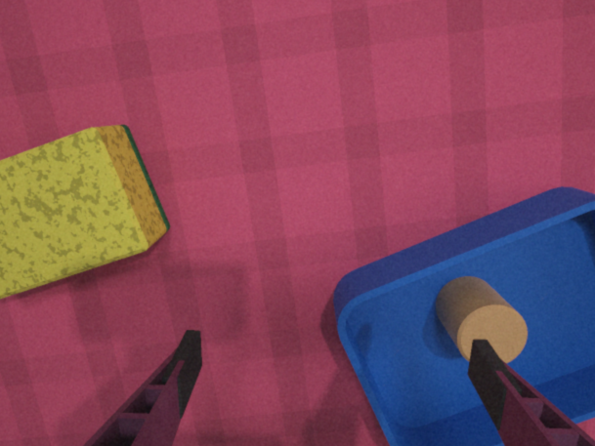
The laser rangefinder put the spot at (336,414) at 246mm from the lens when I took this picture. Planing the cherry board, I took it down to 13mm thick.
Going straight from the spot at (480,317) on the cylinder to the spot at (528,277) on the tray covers 51mm.
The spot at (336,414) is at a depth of 246mm.
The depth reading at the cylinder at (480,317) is 189mm.
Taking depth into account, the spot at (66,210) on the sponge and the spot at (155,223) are 36mm apart.
